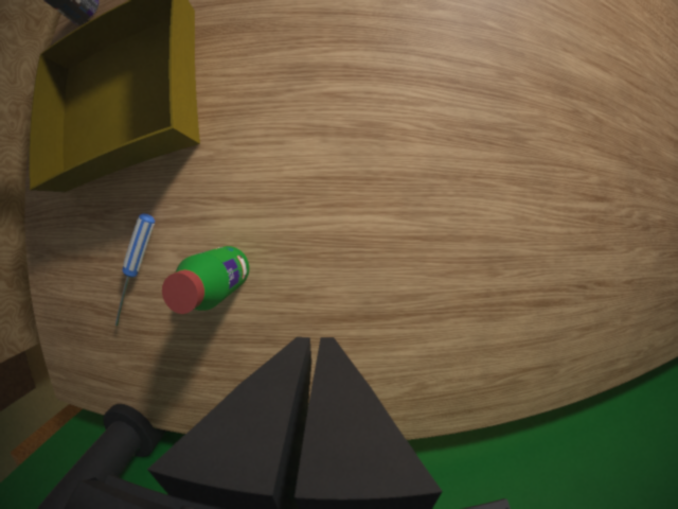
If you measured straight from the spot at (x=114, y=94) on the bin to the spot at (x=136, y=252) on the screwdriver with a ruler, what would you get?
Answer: Roughly 212 mm in a straight line.
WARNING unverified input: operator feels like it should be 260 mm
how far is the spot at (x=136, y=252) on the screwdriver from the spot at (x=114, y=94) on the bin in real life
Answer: Roughly 212 mm in a straight line.
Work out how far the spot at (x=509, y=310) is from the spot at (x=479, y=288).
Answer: It's about 56 mm.
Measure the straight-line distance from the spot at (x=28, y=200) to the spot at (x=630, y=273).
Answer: Straight line: 967 mm.
